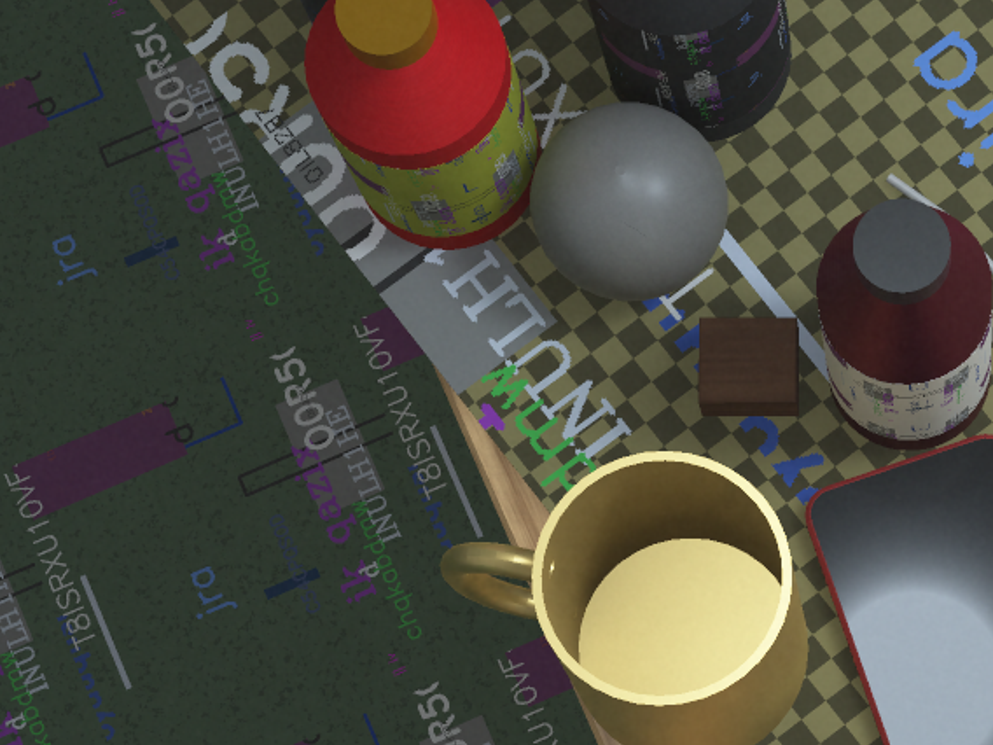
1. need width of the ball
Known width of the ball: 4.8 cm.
4.8 cm
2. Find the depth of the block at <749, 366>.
roughly 90.8 cm
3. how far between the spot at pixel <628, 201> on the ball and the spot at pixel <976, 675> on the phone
roughly 14.3 cm
